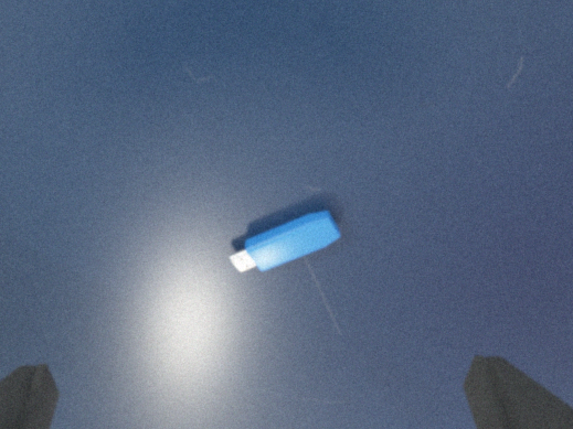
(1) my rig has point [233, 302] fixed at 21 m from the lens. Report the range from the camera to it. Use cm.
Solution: Roughly 21 centimetres. The 21 m figure must have the wrong number or unit.
